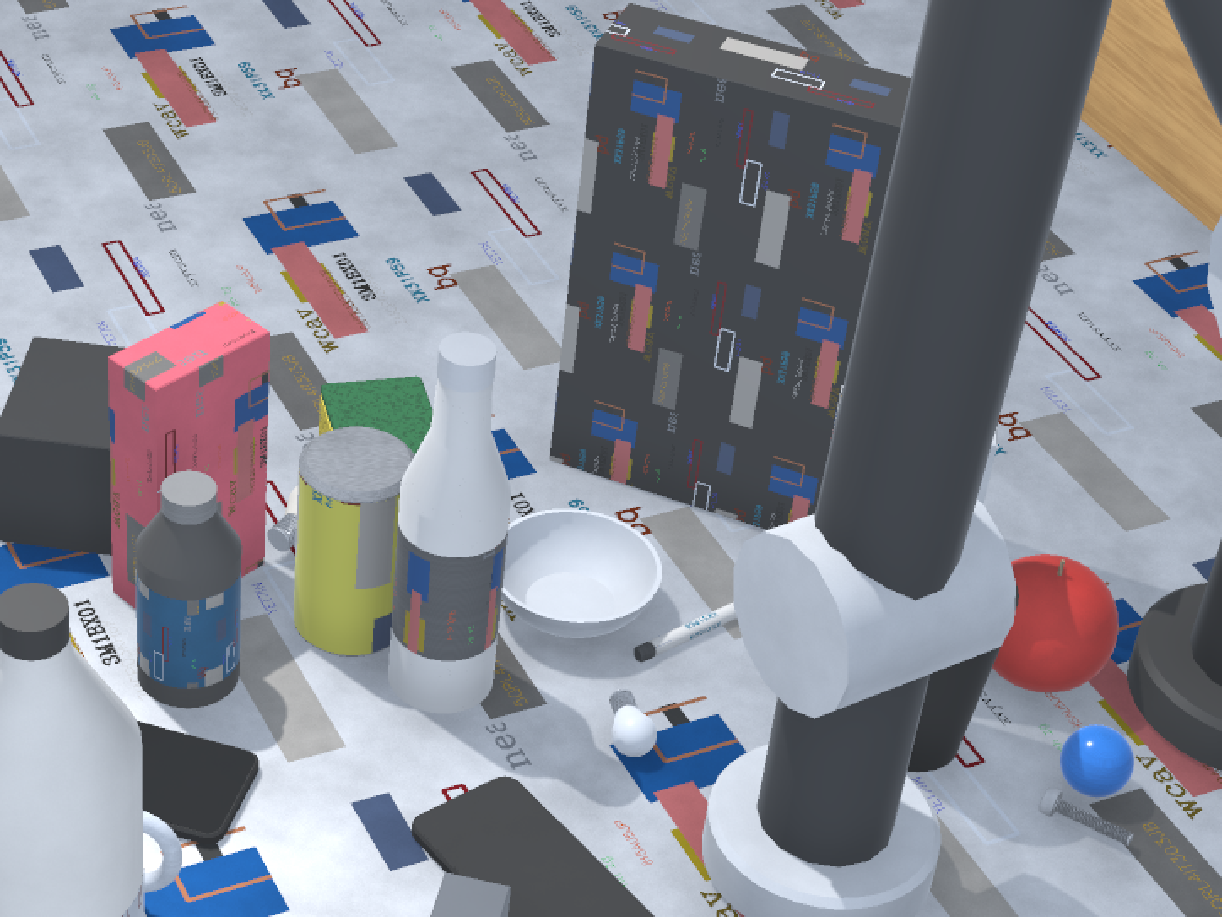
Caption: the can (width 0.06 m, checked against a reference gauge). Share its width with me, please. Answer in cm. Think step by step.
Real size ≈ 6.0 cm (your figure)
There's nothing to calculate: the width is 6.0 cm.
